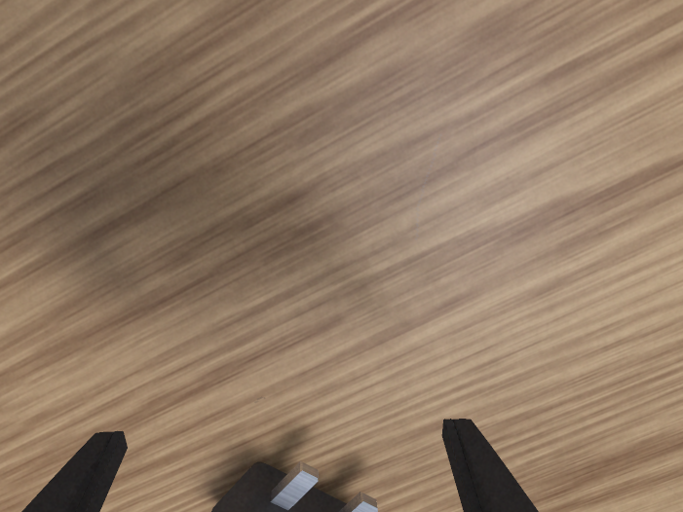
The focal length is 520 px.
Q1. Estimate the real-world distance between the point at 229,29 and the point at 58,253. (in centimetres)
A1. Approx. 7 centimeters.

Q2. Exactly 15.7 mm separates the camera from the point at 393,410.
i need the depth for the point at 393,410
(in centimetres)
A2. It looks closer to 15.7 centimeters, so I'd double-check that 15.7 mm.

